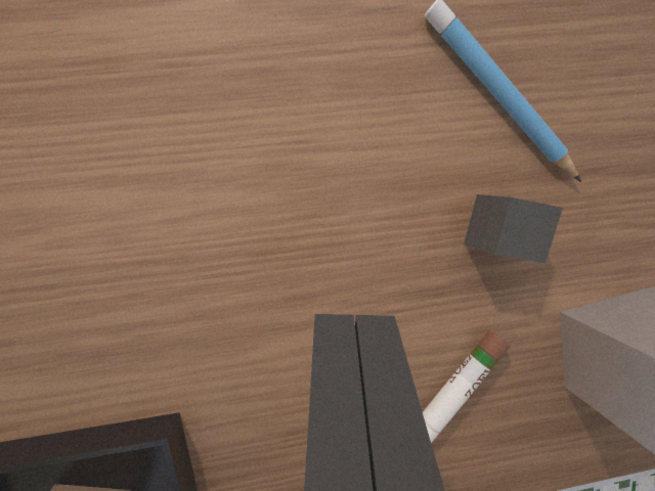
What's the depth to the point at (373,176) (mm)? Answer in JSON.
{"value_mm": 194}
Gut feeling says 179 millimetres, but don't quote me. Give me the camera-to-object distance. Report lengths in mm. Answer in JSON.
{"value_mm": 194}
